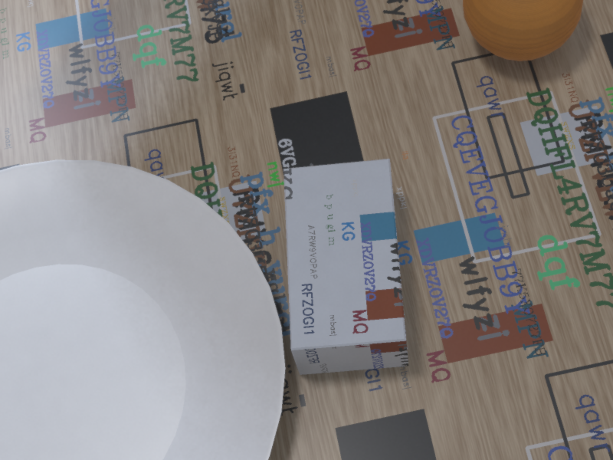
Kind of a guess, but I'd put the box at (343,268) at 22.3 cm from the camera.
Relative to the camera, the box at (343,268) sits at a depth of 57.3 cm.
